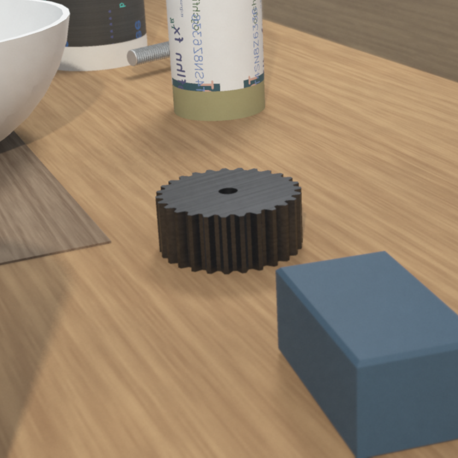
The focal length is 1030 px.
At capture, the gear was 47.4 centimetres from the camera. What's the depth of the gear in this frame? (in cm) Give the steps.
Depth ≈ 47.4 cm, as given
There's nothing to calculate: the depth is 47.4 cm.
